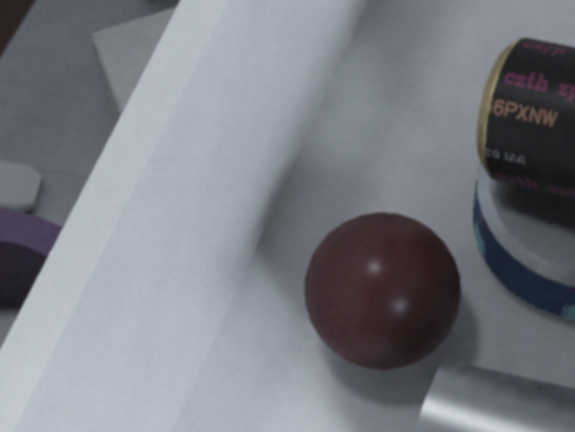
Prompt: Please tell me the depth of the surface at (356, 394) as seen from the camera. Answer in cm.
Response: 69.8 centimetres

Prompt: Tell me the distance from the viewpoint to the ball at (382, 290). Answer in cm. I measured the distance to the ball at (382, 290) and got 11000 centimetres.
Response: 11000 centimetres can't be right. It looks like about 65.9 centimetres.

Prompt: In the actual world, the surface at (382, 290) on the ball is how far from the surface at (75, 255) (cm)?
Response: 15.2 centimetres

